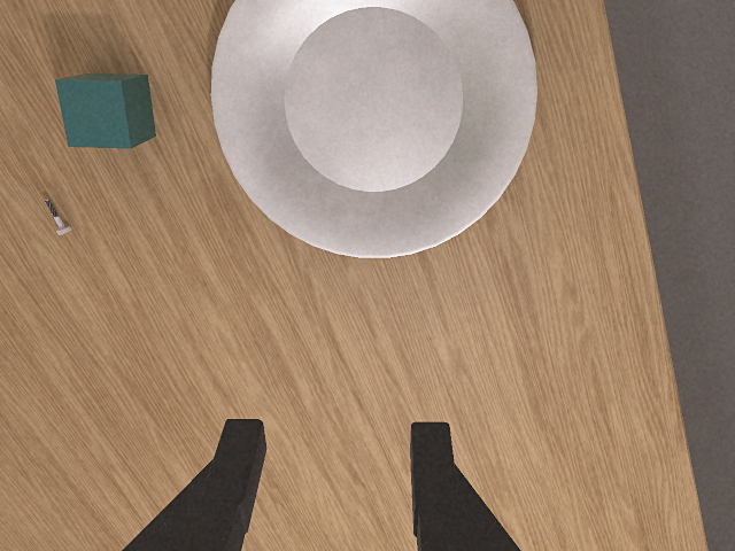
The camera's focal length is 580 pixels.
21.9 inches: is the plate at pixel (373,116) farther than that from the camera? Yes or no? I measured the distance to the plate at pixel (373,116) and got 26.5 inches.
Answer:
yes
